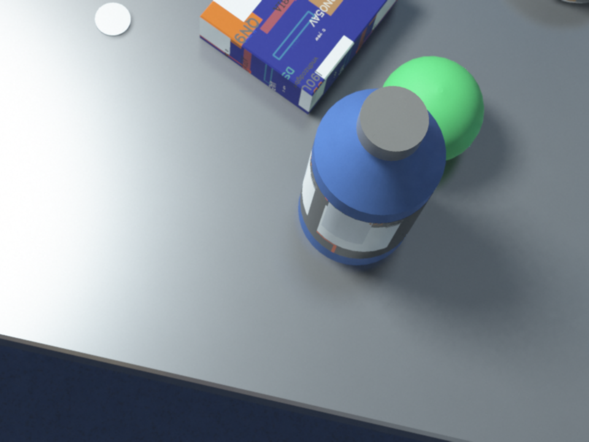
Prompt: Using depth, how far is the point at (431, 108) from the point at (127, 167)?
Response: 167 millimetres

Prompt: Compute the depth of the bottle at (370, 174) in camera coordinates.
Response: 538 millimetres

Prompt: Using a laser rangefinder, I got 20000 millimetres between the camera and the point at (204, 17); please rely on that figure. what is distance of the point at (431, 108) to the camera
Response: 617 millimetres

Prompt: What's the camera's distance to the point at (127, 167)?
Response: 654 millimetres

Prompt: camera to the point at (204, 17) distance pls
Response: 20000 millimetres can't be right. It looks like about 649 millimetres.

